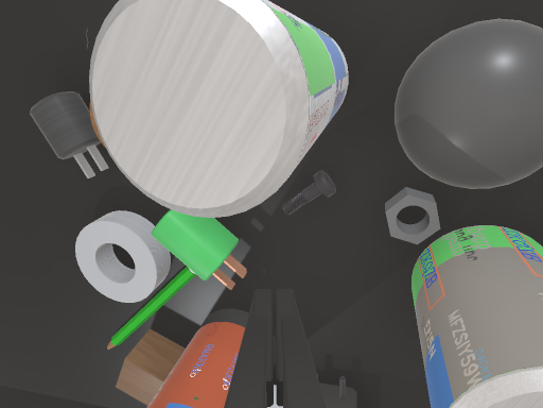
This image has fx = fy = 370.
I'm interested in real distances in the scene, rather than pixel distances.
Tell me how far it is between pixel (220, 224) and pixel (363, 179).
9.4 cm
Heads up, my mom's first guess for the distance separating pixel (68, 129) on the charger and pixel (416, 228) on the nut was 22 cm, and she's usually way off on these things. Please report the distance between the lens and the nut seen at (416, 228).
20.4 cm
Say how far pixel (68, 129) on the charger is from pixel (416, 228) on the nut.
21 cm
